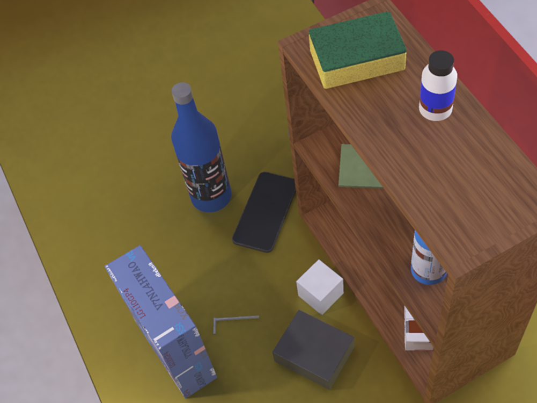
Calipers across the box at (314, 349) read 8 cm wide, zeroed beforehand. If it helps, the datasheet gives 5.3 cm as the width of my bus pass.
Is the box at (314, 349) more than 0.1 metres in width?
no

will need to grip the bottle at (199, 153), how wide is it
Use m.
~0.05 metres

